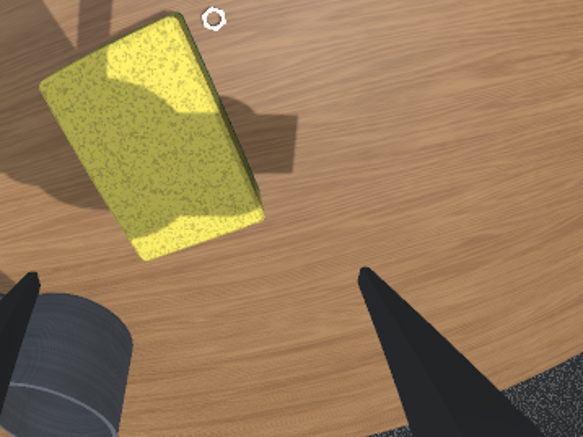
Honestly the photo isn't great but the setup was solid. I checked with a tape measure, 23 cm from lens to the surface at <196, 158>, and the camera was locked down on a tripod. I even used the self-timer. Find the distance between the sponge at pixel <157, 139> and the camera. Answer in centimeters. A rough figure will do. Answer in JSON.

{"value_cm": 22}

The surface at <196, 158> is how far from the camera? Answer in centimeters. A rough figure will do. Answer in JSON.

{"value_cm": 23}

